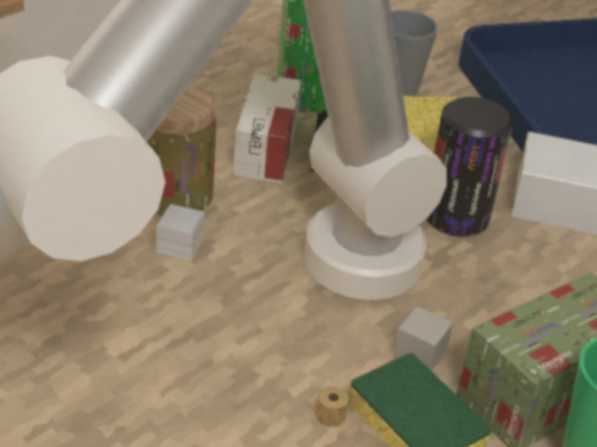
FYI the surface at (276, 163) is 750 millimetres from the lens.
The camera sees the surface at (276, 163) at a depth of 750 millimetres.
